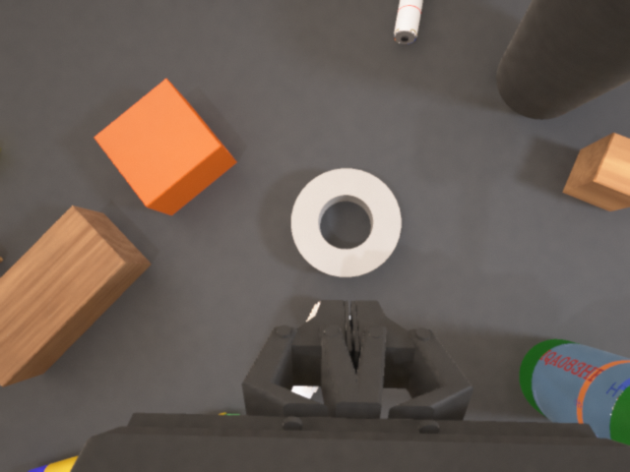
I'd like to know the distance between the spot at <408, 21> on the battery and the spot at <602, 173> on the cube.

approx. 14.1 centimeters

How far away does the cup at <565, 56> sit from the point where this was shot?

approx. 16.7 centimeters

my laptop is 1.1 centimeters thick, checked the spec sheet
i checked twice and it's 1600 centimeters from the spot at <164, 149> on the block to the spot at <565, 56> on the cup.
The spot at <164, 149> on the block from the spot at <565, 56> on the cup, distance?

I think there's been a mix-up: it looks like 20.7 centimeters, not 1600 centimeters.

